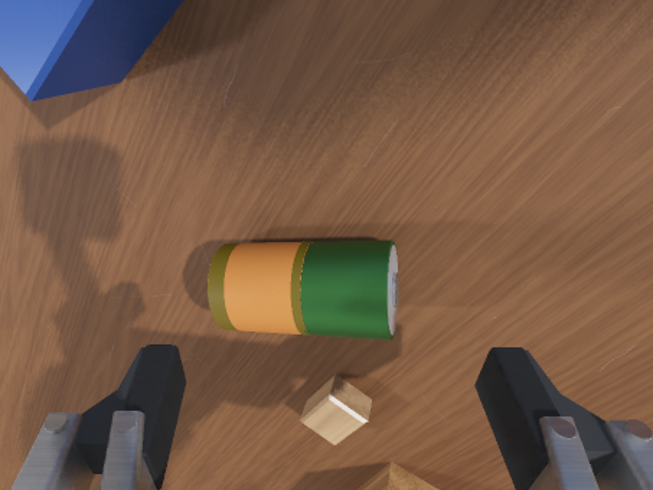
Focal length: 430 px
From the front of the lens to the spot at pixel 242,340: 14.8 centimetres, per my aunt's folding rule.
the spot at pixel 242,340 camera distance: 14.8 centimetres
